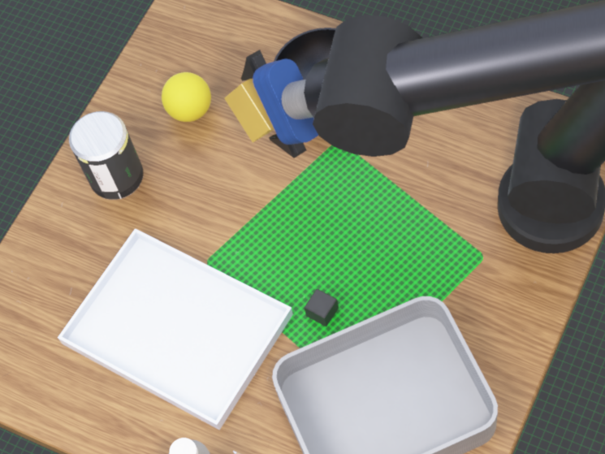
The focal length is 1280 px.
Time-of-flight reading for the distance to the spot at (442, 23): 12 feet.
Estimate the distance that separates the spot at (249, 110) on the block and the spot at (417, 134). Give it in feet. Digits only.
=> 1.1
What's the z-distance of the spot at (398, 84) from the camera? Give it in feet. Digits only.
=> 5.5
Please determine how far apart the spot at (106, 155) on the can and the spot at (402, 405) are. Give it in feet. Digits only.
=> 2
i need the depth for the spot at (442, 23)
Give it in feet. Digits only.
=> 12
